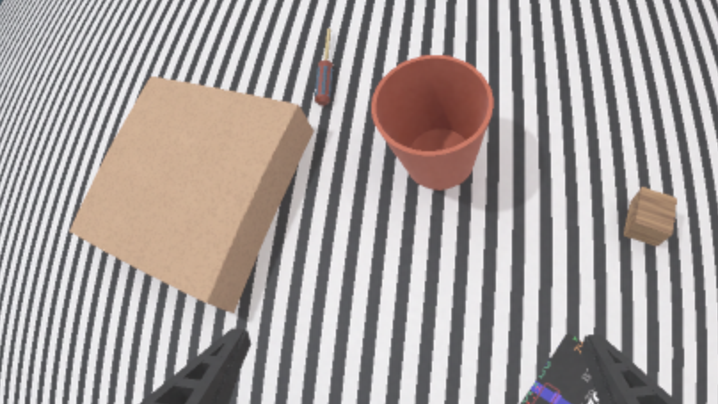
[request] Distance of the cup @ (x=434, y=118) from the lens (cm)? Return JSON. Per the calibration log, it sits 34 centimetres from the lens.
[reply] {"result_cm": 34}
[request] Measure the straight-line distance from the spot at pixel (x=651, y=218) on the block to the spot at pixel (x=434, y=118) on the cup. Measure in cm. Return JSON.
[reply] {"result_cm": 16.9}
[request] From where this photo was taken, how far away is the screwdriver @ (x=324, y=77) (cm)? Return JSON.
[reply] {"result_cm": 38.1}
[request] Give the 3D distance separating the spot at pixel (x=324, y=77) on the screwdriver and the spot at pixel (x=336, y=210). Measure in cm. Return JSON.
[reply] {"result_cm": 11.5}
